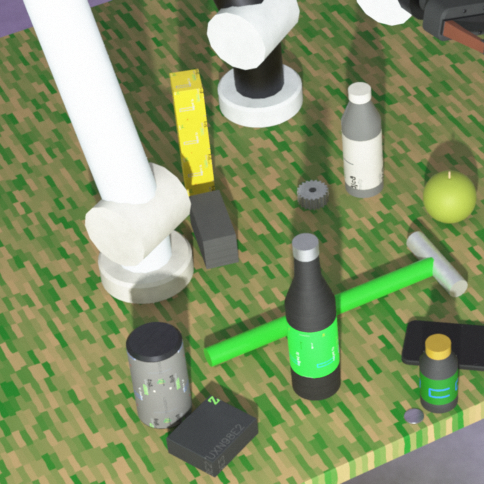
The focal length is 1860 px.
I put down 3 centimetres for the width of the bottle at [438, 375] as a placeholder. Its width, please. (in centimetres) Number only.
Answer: 4
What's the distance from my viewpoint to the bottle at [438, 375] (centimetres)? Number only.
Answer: 218
